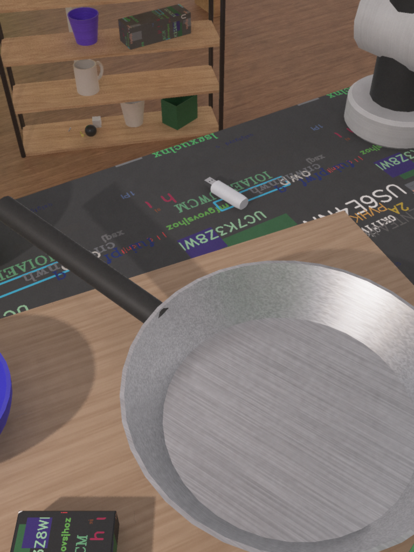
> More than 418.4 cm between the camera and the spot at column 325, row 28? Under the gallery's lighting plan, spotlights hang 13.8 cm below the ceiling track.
No
